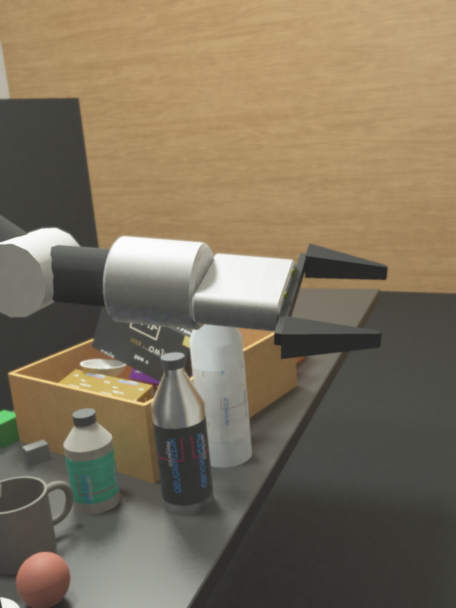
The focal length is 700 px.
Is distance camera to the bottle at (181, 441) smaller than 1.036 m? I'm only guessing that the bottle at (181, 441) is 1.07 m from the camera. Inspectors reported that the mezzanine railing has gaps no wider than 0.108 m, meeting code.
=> Yes.
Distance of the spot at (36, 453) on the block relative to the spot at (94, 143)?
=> 4.36 m.
